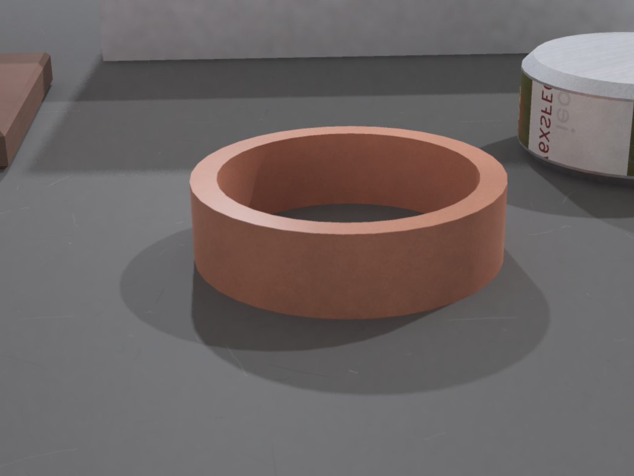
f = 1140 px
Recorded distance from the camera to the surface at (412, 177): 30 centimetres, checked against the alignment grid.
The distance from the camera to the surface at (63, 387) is 22 centimetres.
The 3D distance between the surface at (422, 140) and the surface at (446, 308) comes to 6 centimetres.
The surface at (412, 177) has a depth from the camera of 30 centimetres.
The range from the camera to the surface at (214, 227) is 25 centimetres.
